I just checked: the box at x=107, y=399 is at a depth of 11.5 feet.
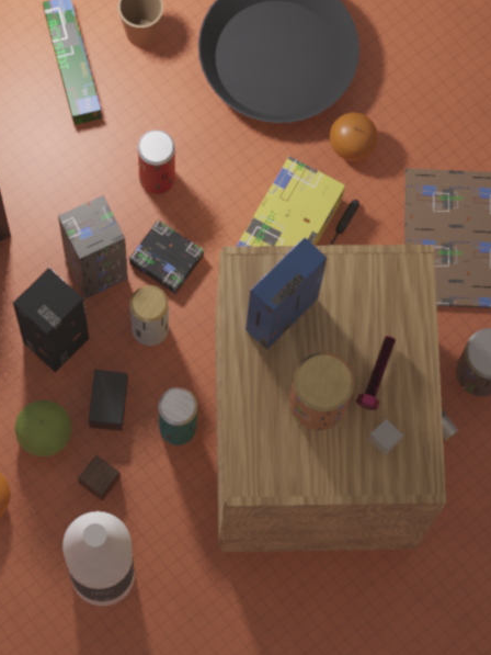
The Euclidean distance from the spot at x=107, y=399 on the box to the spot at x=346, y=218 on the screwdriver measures 1.7 feet.
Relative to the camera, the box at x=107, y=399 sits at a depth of 11.5 feet.
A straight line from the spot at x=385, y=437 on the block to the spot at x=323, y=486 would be 0.4 feet long.
